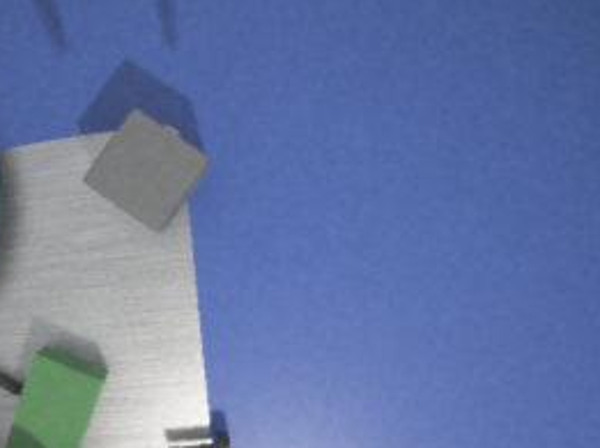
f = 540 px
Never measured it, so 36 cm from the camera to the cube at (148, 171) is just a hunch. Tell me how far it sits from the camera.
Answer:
29.3 cm.
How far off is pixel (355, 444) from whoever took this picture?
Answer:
36.4 cm.
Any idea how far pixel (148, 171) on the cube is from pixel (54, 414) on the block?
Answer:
16.8 cm.
